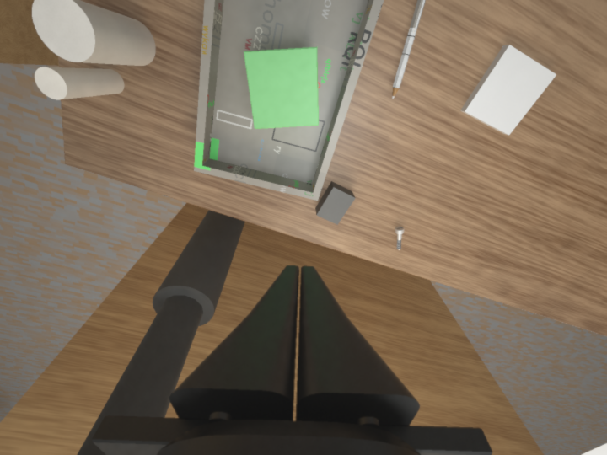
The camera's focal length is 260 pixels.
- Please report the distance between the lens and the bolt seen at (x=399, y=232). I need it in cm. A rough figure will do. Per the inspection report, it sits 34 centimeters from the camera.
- 34 centimeters.
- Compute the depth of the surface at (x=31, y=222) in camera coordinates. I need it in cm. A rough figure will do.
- 128 centimeters.
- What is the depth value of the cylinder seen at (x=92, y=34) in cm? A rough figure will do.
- 17 centimeters.
